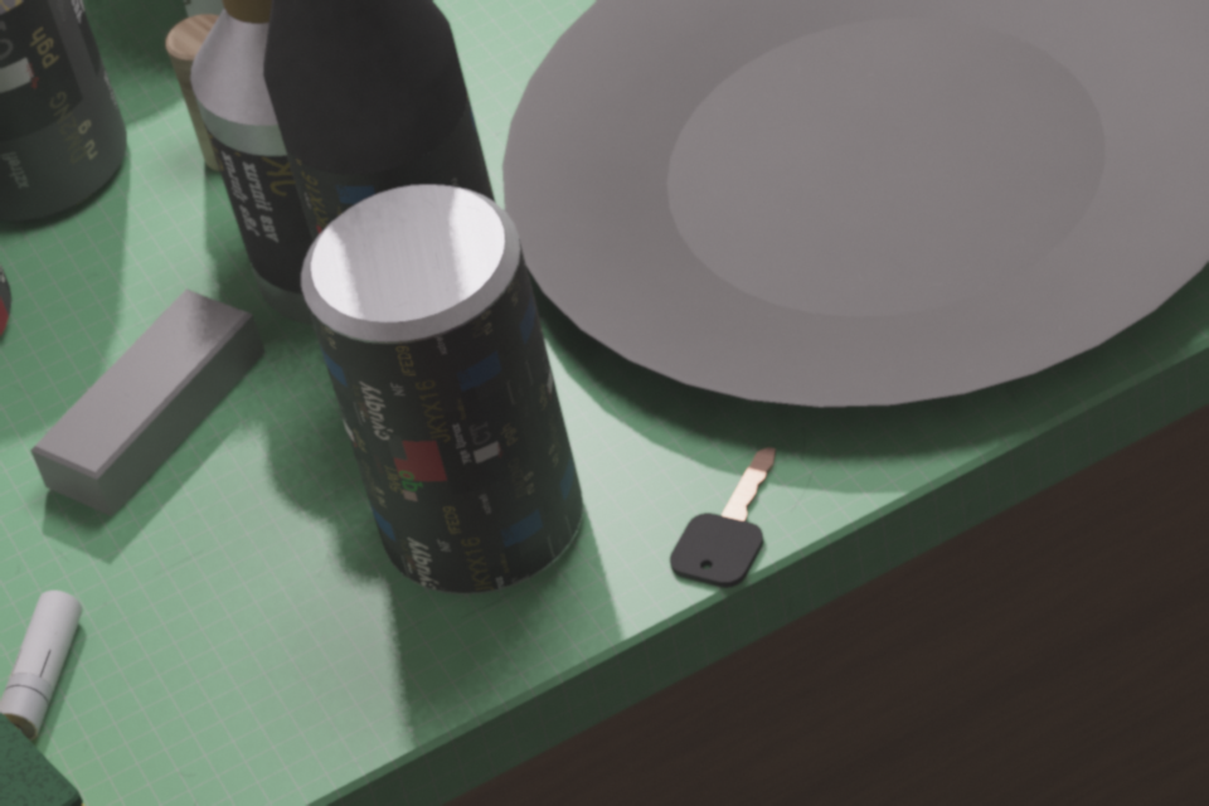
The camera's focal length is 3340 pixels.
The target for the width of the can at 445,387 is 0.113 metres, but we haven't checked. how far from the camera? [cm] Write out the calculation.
Real span ≈ 6.5 cm
Edge pixels: (343, 422), (548, 357)
Apparent span = √((548 − 343)² + (422 − 357)²) = 215 px
Depth = focal length × real span ÷ apparent span = 3340 × 6.5 ÷ 215 = 101.0 cm
